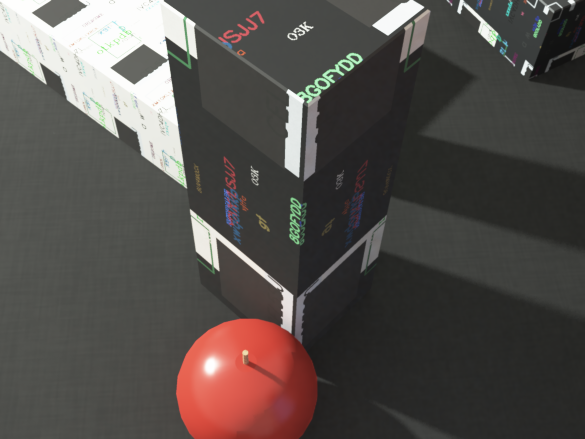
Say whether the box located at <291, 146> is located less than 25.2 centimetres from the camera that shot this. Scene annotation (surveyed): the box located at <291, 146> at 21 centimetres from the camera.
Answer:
Yes
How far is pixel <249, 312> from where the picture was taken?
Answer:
About 31.7 centimetres
